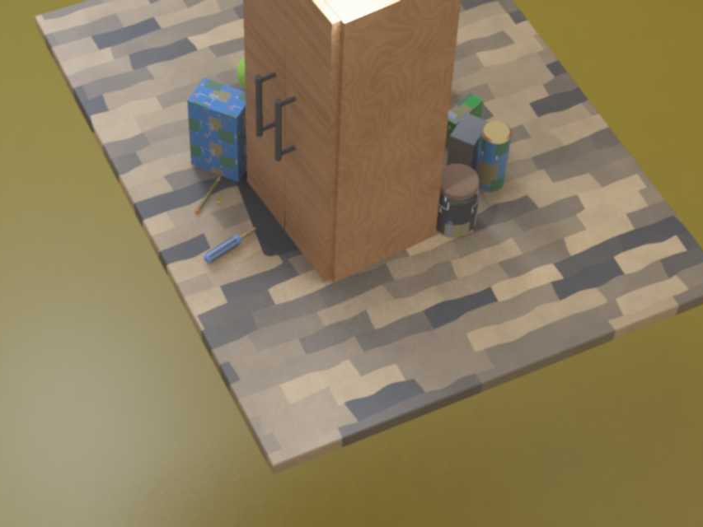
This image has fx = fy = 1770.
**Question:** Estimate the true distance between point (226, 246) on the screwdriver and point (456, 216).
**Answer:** 0.39 m.

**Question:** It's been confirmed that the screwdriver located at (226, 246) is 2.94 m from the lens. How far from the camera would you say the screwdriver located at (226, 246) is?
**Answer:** 2.94 m.

